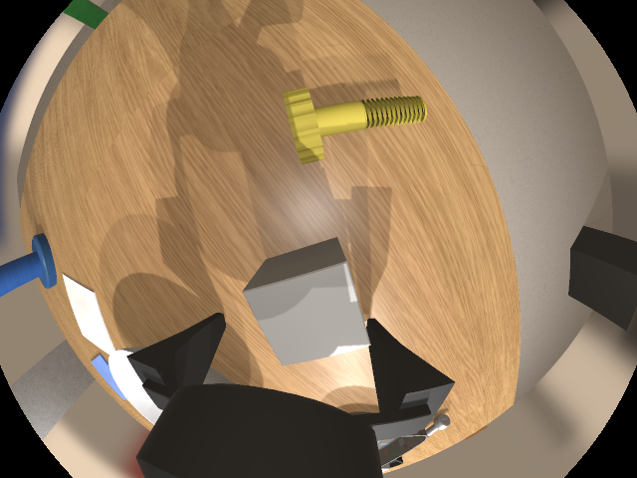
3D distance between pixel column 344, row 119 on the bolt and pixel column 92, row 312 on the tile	337 mm
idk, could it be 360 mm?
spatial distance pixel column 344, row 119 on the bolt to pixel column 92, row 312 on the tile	337 mm
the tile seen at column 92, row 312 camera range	146 mm
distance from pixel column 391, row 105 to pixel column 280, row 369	197 mm
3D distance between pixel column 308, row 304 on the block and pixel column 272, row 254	52 mm
